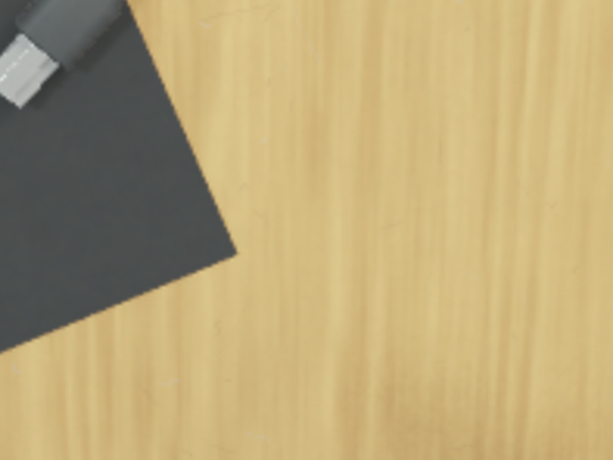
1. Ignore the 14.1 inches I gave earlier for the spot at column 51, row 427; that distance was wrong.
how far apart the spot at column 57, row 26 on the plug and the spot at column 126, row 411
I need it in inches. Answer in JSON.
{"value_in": 4.3}
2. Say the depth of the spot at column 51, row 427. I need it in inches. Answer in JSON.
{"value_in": 16.7}
